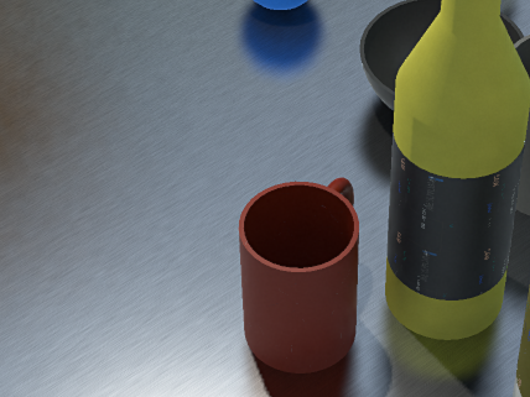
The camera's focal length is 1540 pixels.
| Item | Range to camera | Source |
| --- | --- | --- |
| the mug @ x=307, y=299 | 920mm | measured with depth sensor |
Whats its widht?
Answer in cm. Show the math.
Distance = 92.0 cm, as given
Endpoints: (242, 279), (357, 273)
Apparent size = sqrt((357 - 242)^2 + (279 - 273)^2) = 115 px
Actual size = distance * apparent size / focal length = 92.0 * 115 / 1540 = 6.9 cm
